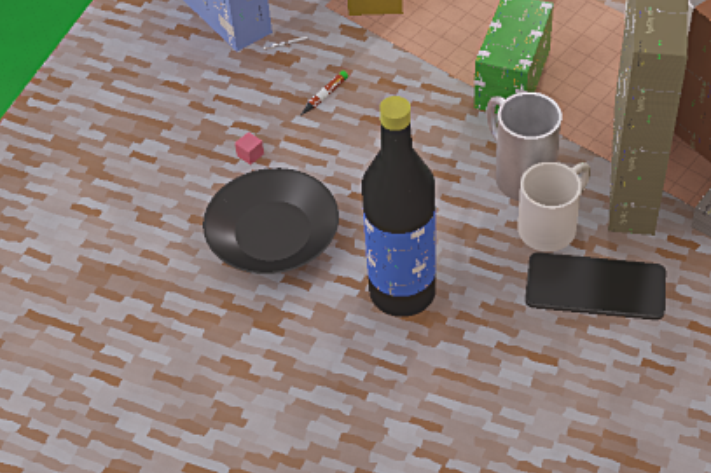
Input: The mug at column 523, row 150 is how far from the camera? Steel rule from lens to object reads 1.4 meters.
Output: 1.4 meters
